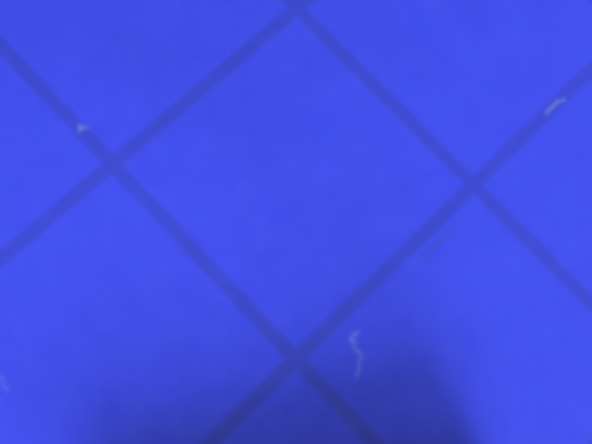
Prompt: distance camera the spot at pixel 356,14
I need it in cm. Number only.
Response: 19.1

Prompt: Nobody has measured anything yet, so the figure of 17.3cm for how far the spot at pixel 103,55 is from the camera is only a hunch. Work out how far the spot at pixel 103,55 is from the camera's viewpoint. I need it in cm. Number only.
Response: 18

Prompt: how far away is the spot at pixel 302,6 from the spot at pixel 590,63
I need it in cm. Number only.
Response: 5.9

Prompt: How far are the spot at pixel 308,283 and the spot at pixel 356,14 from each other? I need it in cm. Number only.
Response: 5.5

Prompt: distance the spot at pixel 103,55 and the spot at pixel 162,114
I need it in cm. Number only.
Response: 1.6

